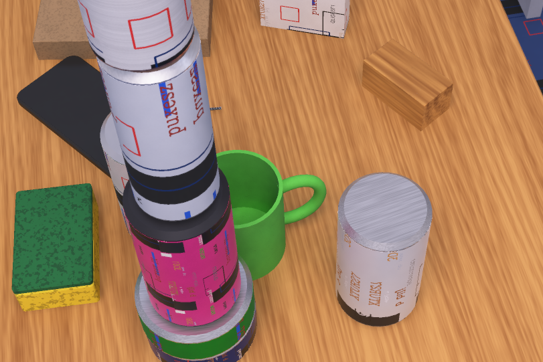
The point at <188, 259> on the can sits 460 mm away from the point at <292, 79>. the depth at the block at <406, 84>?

1168 mm

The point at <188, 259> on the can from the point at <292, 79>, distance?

460 mm

